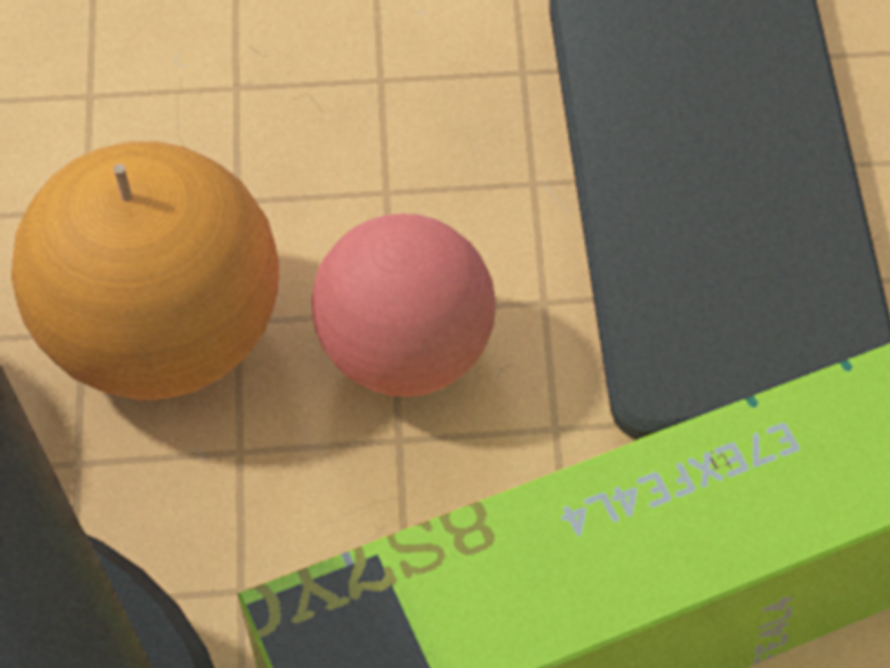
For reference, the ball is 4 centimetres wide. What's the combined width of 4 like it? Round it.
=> 16 centimetres.
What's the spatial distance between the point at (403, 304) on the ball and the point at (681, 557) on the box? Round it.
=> Approx. 9 centimetres.
